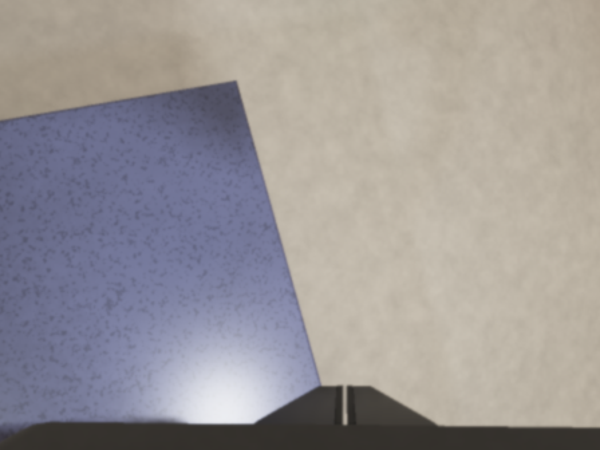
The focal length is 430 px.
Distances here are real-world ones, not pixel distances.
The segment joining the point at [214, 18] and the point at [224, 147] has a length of 102.5 centimetres.
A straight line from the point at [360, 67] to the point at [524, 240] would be 80.7 centimetres long.
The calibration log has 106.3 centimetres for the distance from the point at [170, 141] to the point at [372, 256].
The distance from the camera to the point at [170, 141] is 29 centimetres.
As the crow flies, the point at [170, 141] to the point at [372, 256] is 106.3 centimetres.
